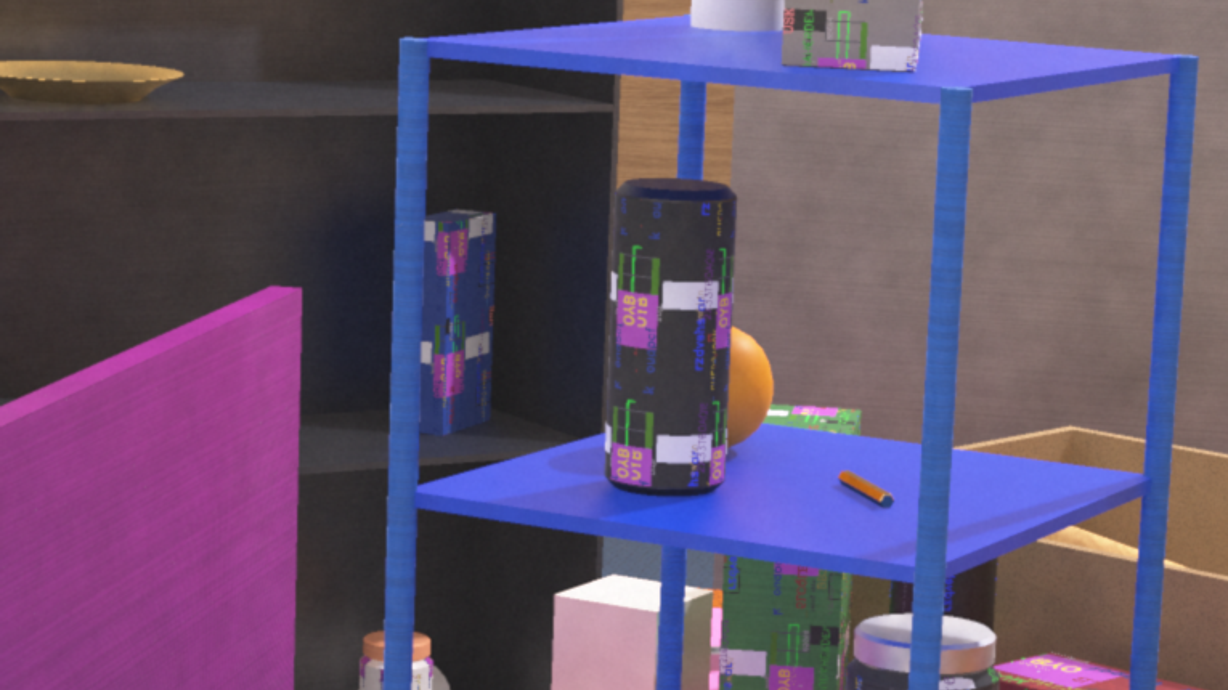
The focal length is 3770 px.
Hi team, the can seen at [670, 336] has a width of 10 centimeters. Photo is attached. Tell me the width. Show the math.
Physical size = 10.0 cm, as given
Answer: 10.0 cm
